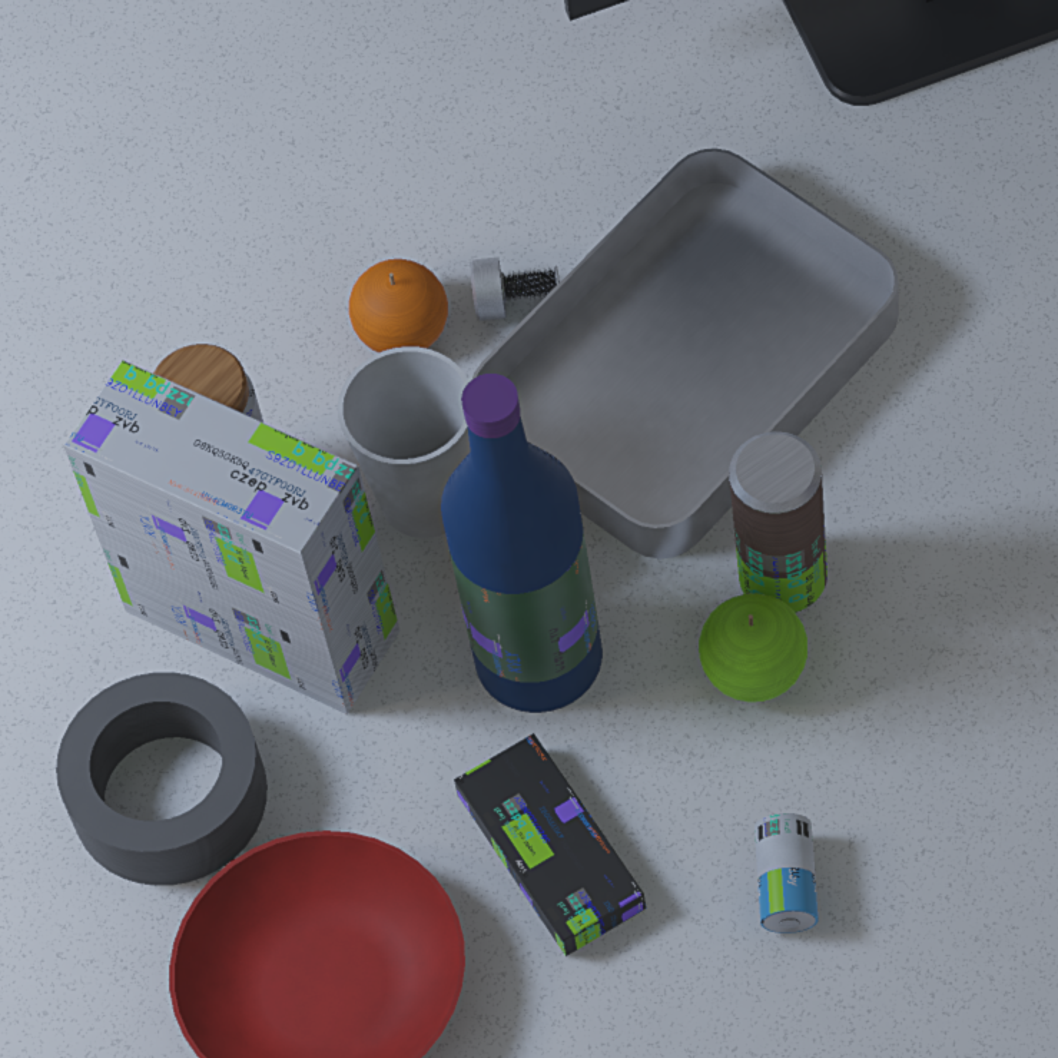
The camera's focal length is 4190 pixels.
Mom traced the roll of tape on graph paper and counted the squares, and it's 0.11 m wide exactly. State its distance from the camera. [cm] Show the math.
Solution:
Actual size ≈ 11.0 cm, as given
Opposite edges: (67, 810), (257, 747)
Apparent size = sqrt((257 - 67)^2 + (810 - 747)^2) = 200 px
Depth = focal length * actual size / apparent size = 4190 * 11.0 / 200 = 230.4 cm
